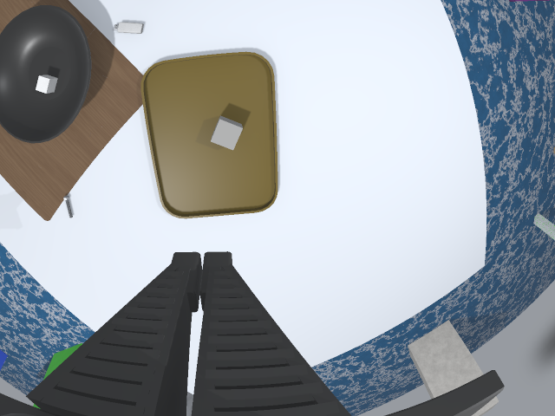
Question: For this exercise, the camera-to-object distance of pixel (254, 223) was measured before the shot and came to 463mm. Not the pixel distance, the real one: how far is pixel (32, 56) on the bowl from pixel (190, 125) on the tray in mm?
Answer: The segment joining pixel (32, 56) on the bowl and pixel (190, 125) on the tray has a length of 294mm.

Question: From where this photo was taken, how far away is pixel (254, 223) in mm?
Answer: The z-distance from the camera to pixel (254, 223) is 463mm.

